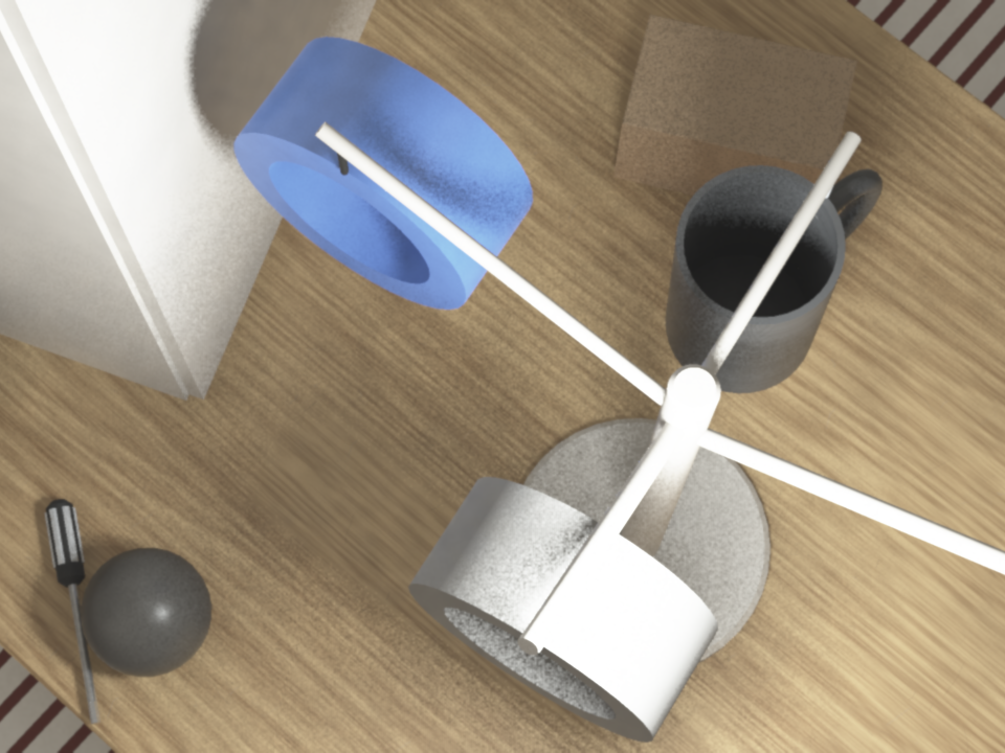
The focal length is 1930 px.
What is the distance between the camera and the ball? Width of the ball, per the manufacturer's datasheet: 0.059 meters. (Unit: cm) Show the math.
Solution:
Real span = 5.9 cm (given)
Edges: (81, 612), (210, 612)
Span in the image = 210 − 81 = 129 px
Distance from the camera = focal length × real span ÷ span in the image = 1930 × 5.9 ÷ 129 = 88.3 cm
